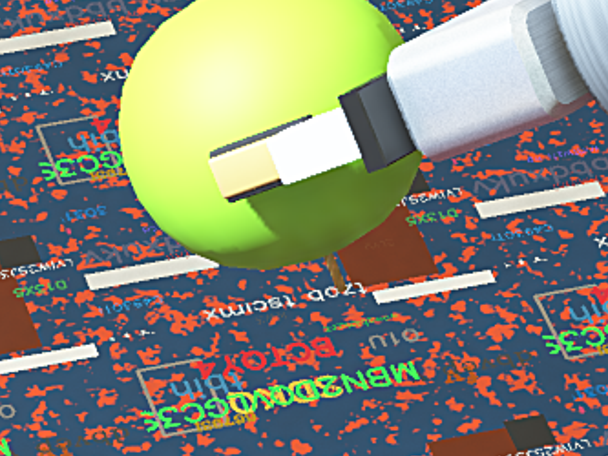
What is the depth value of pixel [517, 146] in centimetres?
~293 cm
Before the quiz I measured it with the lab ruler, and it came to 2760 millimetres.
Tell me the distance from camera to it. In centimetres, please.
276 cm
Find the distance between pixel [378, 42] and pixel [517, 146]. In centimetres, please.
~160 cm
